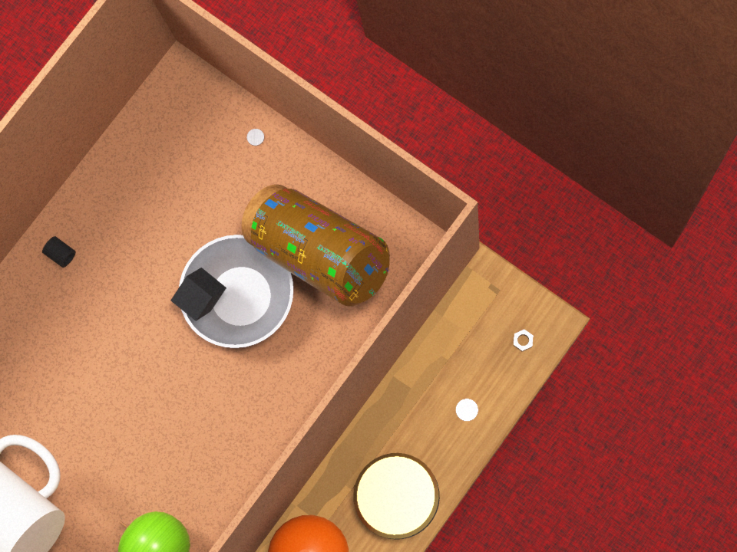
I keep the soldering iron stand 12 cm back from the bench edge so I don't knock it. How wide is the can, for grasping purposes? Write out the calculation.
Depth ≈ 164.2 cm
Edges: (366, 526), (426, 466)
Span in the image = √((426 - 366)² + (526 - 466)²) = 85 px
Focal length ≈ 1660 px
Real span = depth × span in the image / focal length = 164.2 × 85 / 1660 = 8.4 cm
